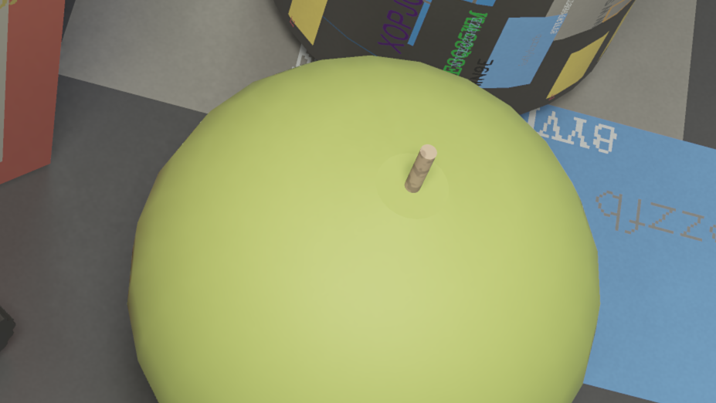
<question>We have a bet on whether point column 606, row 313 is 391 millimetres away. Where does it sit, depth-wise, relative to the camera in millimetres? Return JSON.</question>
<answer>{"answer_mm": 336}</answer>
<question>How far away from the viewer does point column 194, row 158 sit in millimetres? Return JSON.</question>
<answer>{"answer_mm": 268}</answer>
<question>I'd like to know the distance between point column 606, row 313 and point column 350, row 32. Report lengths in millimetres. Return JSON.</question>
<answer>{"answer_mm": 75}</answer>
